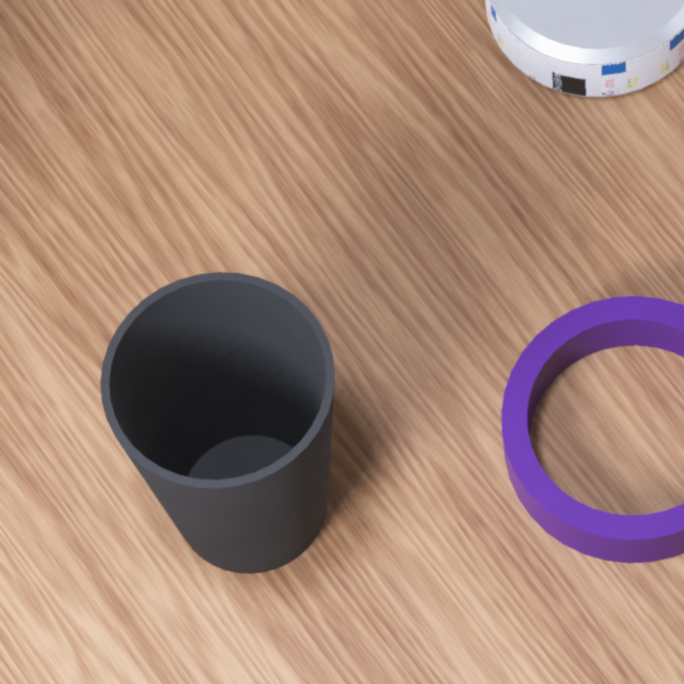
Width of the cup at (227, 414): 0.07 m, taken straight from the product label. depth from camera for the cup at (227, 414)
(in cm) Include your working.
Real size ≈ 7.0 cm (as stated)
Edge pixels: (104, 415), (331, 428)
Size in pixels = sqrt((331 - 104)^2 + (428 - 415)^2) = 227 px
Focal length ≈ 3960 px
Distance = focal length * real size / size in pixels = 3960 * 7.0 / 227 = 122.1 cm
